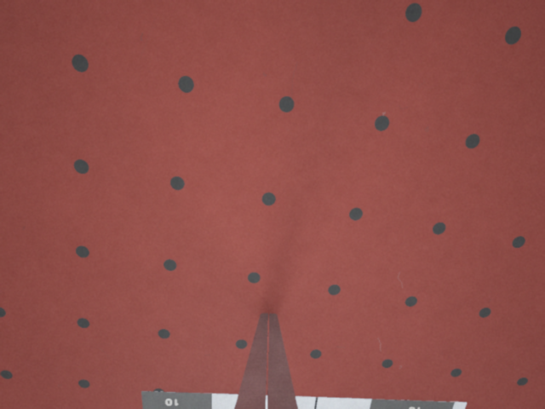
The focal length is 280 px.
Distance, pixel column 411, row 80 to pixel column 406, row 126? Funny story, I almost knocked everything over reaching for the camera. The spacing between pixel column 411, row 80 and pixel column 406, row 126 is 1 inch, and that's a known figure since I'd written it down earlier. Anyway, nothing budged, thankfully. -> 1 inch
